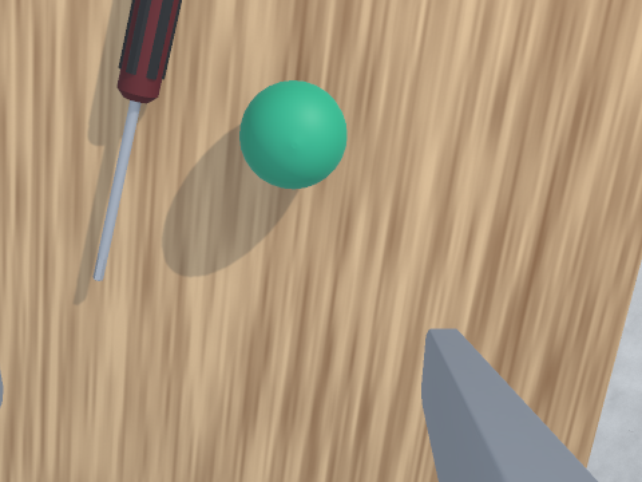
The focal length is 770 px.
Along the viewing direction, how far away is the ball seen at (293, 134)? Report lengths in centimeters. 26.4 cm.
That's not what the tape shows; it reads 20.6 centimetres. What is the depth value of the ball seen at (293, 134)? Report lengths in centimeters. 20.6 cm.
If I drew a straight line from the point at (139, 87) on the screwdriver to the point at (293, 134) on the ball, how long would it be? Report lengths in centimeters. 4.8 cm.
